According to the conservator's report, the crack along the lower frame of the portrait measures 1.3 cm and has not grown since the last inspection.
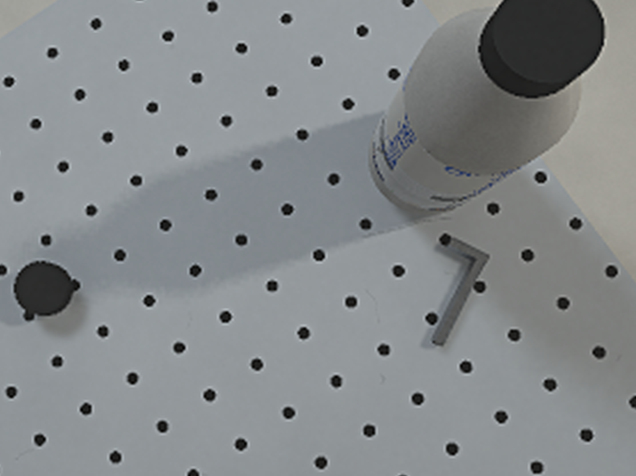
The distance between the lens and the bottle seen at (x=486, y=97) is 23.5 cm.
